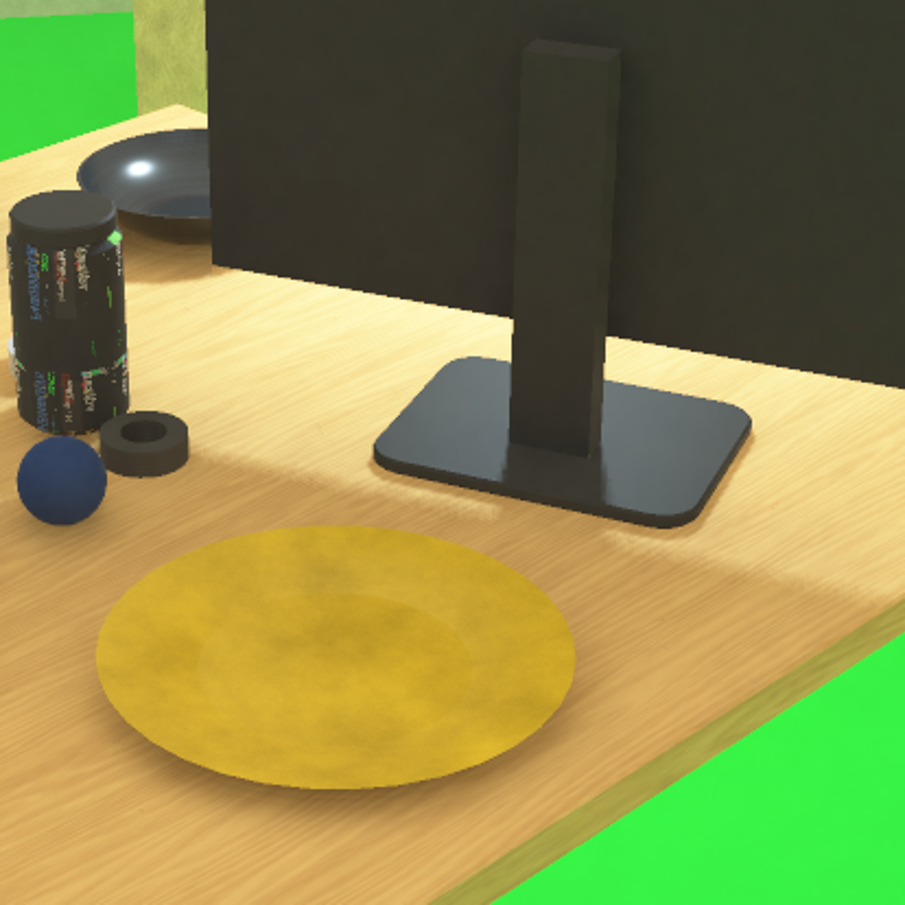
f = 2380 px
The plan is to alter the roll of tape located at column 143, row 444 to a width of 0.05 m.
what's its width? 0.06 m
